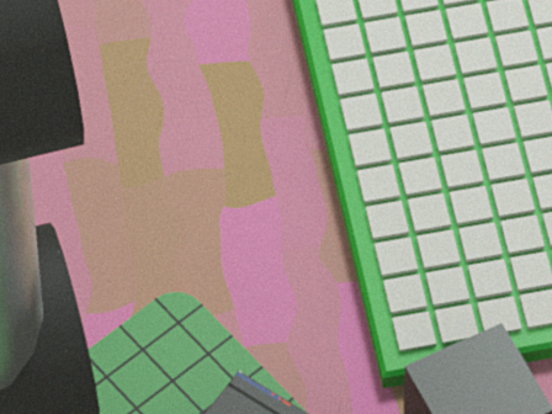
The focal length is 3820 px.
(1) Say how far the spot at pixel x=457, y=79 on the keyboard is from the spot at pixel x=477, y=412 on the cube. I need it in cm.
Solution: 19 cm.
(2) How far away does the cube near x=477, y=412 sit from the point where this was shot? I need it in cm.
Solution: 161 cm.
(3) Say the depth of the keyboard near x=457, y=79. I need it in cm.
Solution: 173 cm.
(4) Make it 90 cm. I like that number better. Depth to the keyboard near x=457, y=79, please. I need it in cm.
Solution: 173 cm.
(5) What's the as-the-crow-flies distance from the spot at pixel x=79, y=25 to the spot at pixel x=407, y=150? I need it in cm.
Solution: 17 cm.
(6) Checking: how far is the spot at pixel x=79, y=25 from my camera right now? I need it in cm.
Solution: 176 cm.
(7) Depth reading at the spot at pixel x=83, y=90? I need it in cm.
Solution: 174 cm.
